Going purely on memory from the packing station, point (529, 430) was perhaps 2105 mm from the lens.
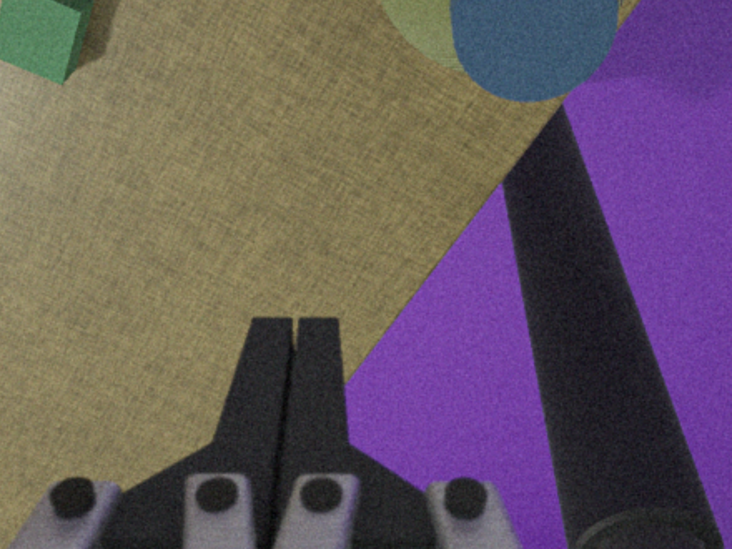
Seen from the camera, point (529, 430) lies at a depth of 1584 mm.
